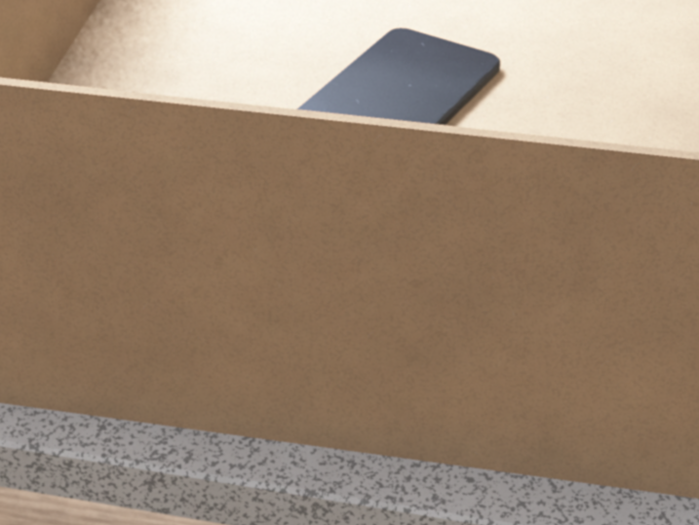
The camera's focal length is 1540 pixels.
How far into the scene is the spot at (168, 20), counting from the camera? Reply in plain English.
It's 98.6 centimeters away.

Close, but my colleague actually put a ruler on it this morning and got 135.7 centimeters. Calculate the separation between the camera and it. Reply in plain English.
Based on your figure, 135.7 centimeters.

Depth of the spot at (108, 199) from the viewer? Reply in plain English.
The depth is 85.4 centimeters.

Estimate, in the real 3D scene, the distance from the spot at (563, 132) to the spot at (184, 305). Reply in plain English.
I get 44.2 centimeters.

